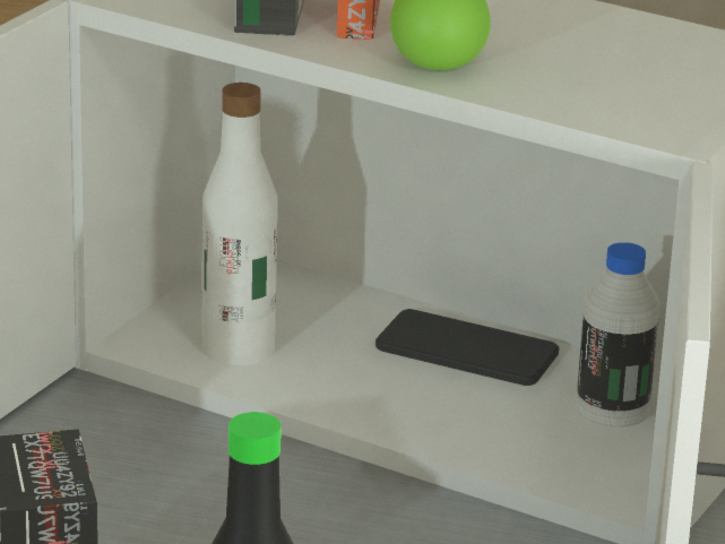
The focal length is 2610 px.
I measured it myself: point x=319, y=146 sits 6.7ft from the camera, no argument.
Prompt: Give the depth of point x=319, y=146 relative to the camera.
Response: 6.7ft

